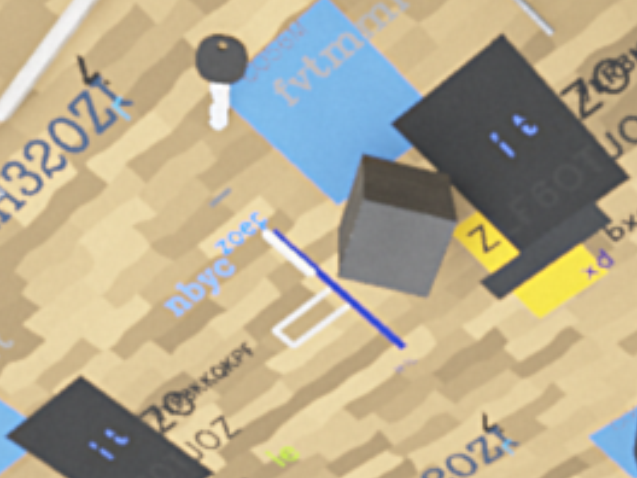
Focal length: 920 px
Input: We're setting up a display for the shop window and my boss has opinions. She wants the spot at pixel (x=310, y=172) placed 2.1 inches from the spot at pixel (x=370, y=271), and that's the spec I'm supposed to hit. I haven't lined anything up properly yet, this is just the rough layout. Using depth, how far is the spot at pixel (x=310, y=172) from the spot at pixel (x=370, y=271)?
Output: They're about 2.3 inches apart.
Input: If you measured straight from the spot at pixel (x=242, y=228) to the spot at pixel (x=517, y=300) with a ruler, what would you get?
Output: Straight line: 5.8 inches.
